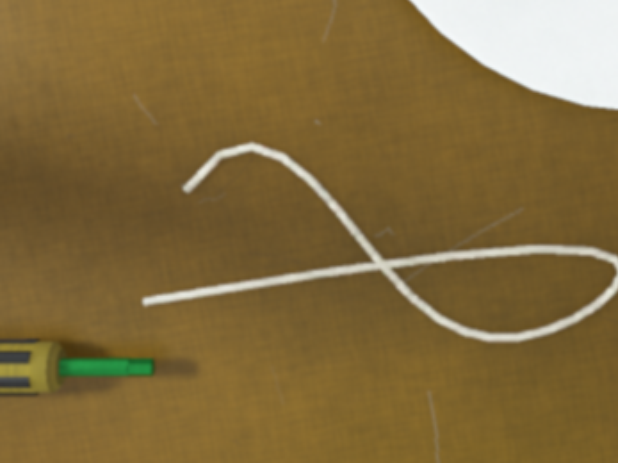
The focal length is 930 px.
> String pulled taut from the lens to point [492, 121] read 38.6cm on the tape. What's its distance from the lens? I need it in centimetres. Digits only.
38.6
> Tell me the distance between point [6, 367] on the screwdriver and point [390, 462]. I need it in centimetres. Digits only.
16.7
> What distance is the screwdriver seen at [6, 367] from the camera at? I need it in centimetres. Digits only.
38.8
